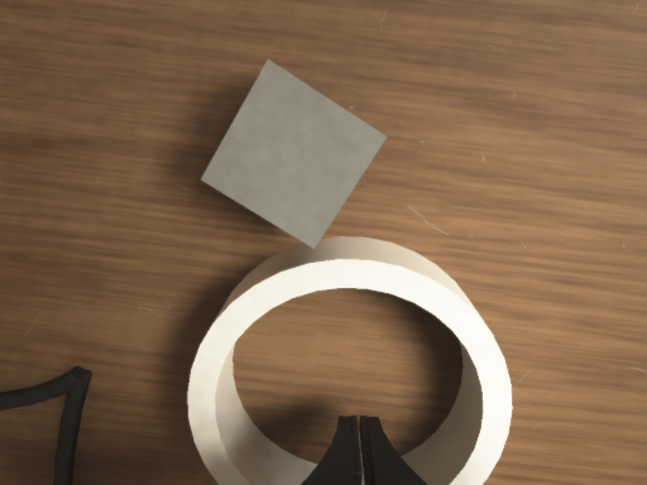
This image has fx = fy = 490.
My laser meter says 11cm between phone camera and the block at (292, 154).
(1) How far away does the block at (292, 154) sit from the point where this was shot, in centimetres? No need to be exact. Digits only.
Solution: 11
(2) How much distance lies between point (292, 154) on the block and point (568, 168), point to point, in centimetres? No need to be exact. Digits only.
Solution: 8
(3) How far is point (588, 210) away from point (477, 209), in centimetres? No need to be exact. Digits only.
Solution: 3
